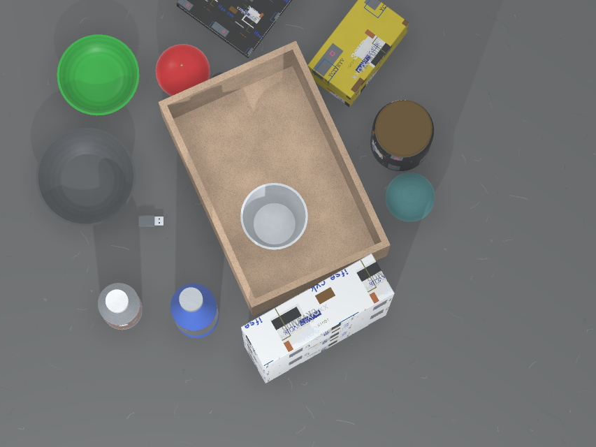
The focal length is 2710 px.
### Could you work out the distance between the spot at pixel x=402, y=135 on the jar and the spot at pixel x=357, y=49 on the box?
0.5 feet

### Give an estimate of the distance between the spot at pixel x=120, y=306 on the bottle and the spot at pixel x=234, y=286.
0.6 feet

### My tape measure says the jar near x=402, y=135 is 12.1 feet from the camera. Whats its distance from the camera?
12.1 feet

